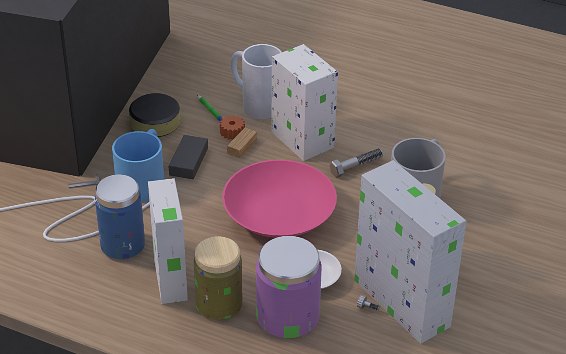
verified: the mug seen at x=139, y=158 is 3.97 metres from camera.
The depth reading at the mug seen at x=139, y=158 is 3.97 metres.
